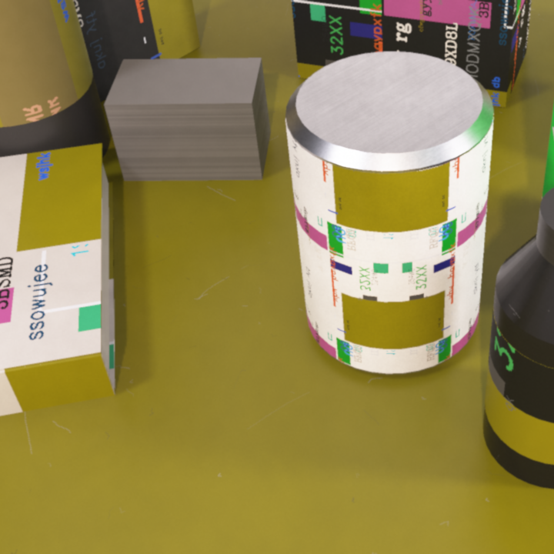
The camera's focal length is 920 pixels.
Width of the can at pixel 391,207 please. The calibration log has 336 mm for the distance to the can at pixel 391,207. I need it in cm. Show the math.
Distance ≈ 33.6 cm (from the question)
Edge pixels: (295, 213), (485, 213)
Span in the image = 485 - 295 = 190 px
Real span = distance × span in the image / focal length = 33.6 × 190 / 920 = 6.9 cm
